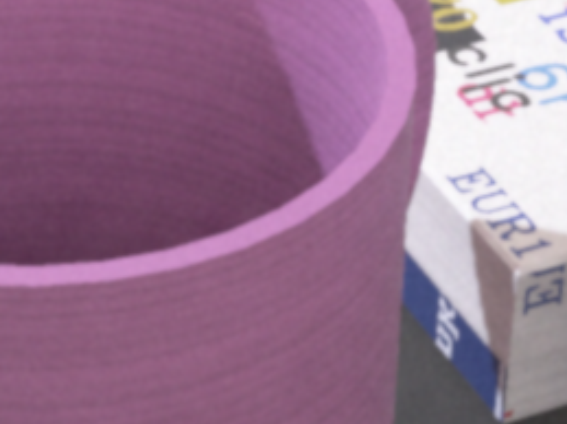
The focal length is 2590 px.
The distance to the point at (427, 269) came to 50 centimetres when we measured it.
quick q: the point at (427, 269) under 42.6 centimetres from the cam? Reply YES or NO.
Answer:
NO
